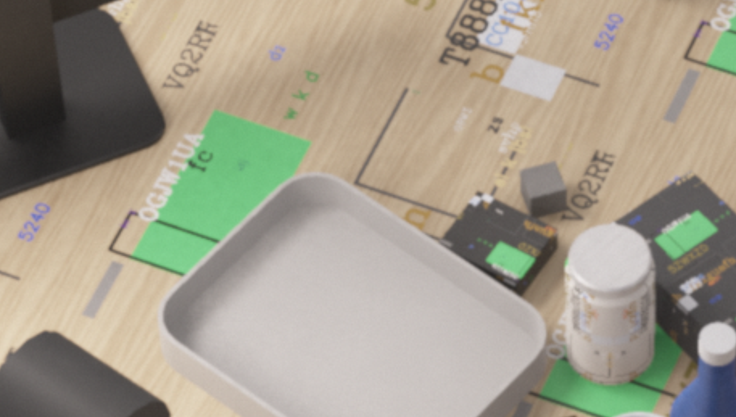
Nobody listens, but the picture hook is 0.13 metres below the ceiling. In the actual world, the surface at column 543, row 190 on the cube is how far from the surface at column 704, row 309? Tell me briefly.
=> 0.21 metres or so.
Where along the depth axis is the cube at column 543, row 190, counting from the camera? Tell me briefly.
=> Depth: 4.62 metres.
